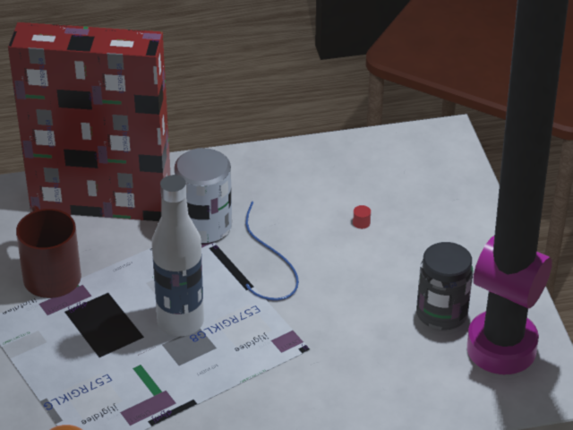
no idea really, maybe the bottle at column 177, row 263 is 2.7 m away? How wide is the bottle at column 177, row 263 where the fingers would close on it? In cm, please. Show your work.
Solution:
Depth ≈ 194.9 cm
Endpoints: (152, 256), (200, 254)
Span in pixels = √((200 − 152)² + (256 − 254)²) = 48 px
Focal length ≈ 1610 px
Real span = depth × span in pixels / focal length = 194.9 × 48 / 1610 = 5.8 cm
